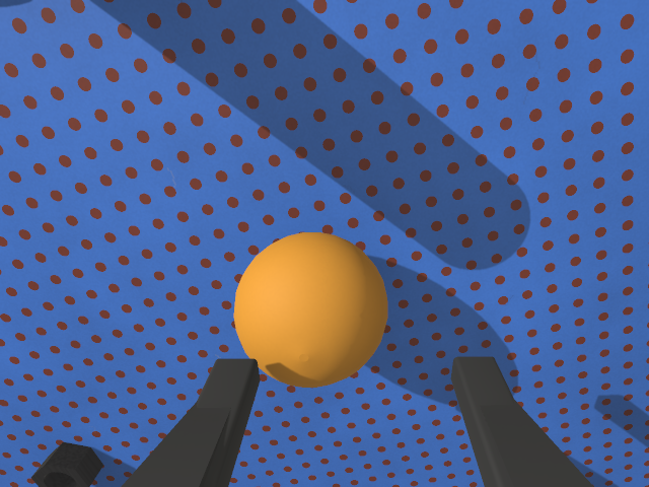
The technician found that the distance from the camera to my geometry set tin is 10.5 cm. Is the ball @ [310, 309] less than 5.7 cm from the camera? No.
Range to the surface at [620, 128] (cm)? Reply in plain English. 10.3 cm or so.
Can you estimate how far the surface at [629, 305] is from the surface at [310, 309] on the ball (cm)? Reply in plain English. About 11.7 cm.
